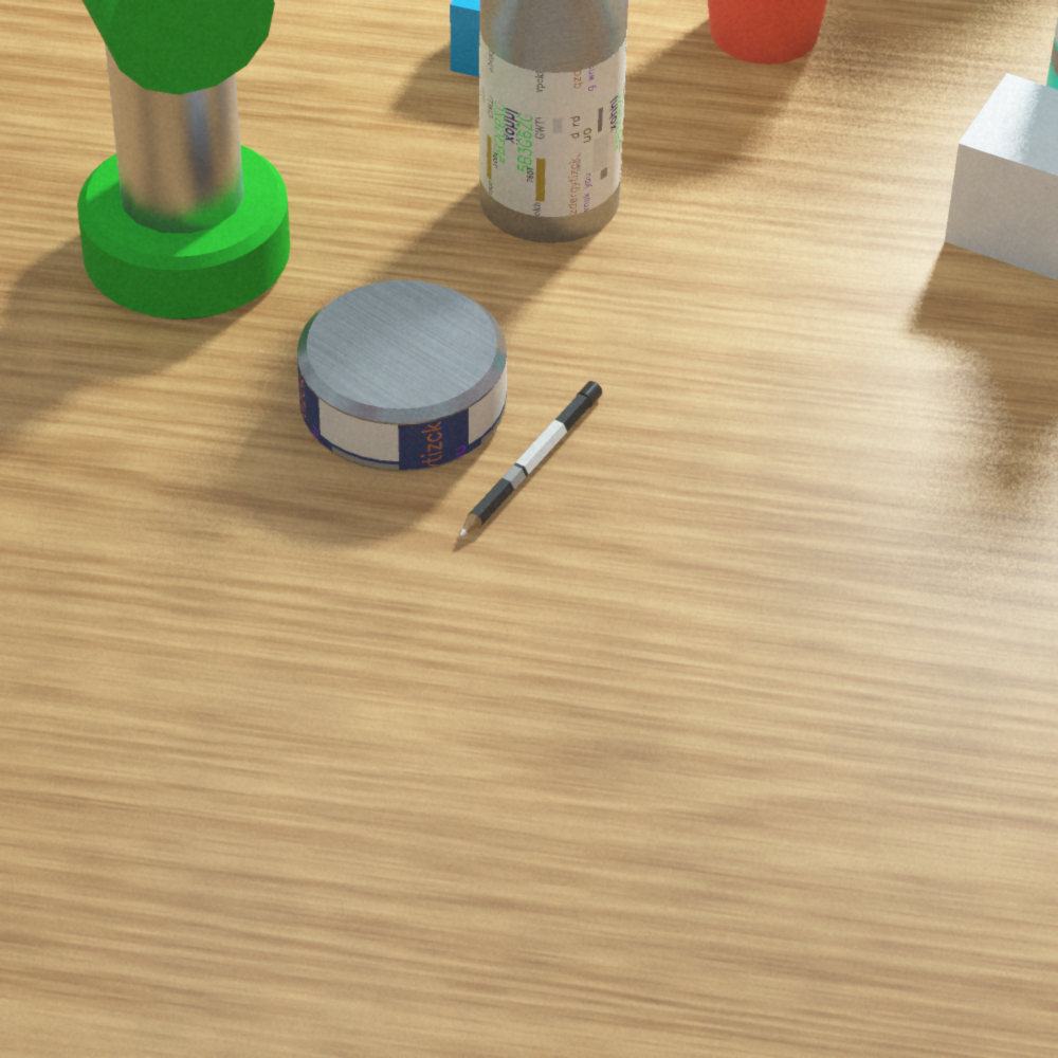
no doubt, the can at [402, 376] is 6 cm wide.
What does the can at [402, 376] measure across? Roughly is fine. 6 cm
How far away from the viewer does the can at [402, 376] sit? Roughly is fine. 89 cm
